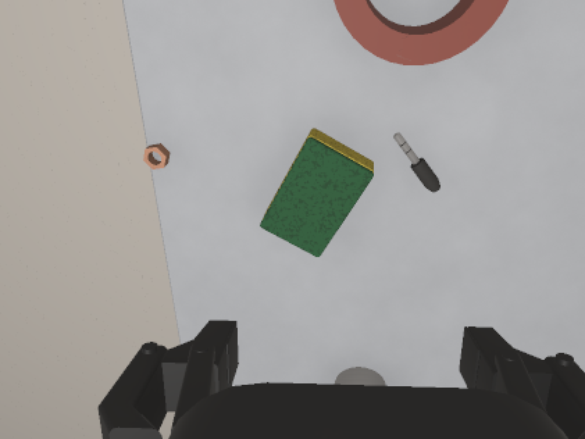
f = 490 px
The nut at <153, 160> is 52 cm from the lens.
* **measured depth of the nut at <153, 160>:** 52 cm
